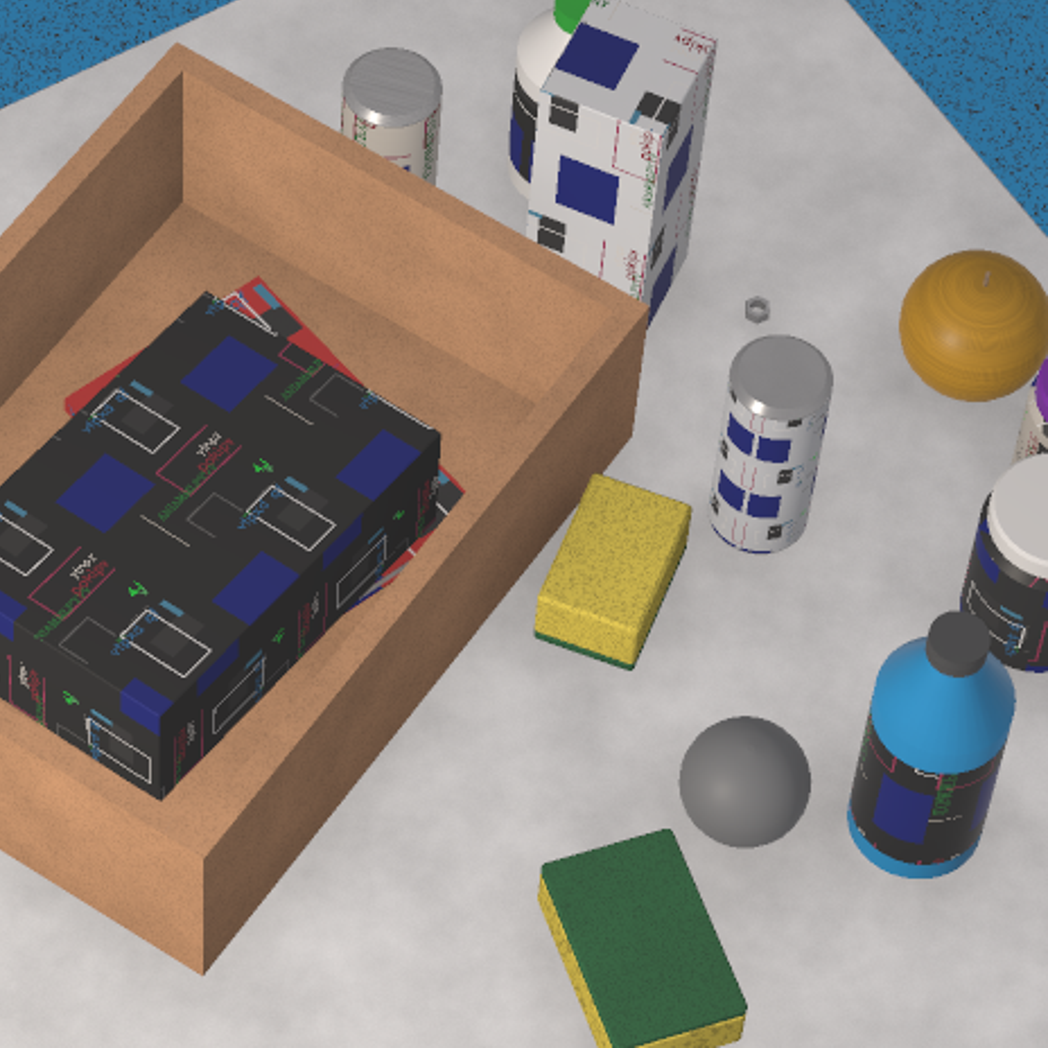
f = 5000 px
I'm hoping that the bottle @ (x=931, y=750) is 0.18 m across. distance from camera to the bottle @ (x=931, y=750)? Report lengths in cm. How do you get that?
Real size ~ 6.6 cm
Edge pixels: (866, 727), (998, 760)
Apparent size = sqrt((998 - 866)**2 + (760 - 727)**2) = 136 px
Distance = focal length * real size / apparent size = 5000 * 6.6 / 136 = 242.6 cm
